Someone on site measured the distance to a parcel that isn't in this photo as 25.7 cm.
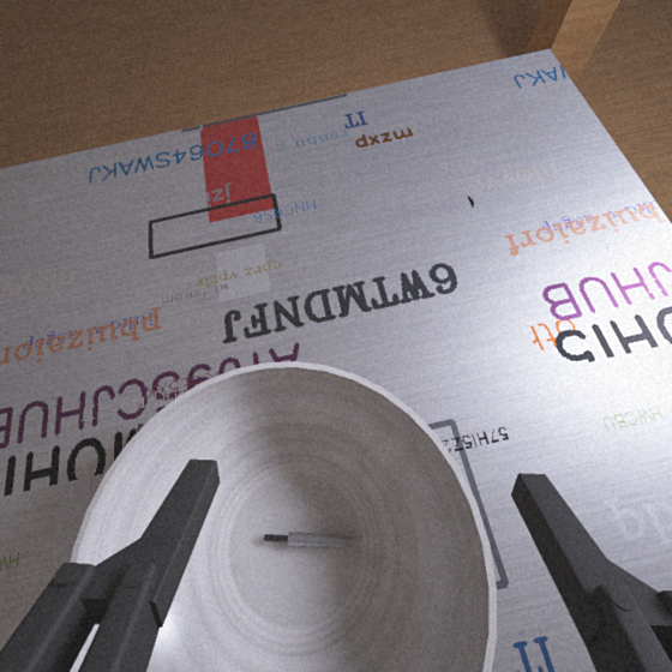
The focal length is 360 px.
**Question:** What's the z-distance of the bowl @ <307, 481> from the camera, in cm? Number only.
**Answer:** 21.3

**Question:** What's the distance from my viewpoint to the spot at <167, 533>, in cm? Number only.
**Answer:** 9

